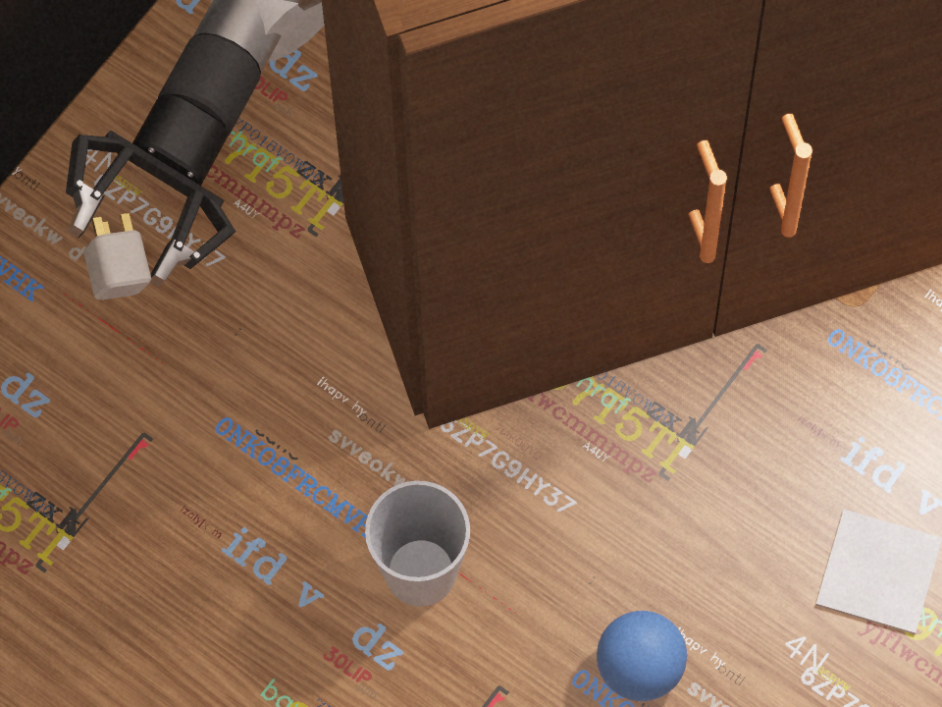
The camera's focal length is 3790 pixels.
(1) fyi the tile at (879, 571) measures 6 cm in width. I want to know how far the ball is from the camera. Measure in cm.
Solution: About 219 centimeters
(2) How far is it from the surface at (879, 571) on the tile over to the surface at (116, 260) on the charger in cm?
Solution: About 49 centimeters
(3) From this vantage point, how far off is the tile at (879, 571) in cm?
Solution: About 226 centimeters
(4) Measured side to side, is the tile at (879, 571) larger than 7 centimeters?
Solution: No
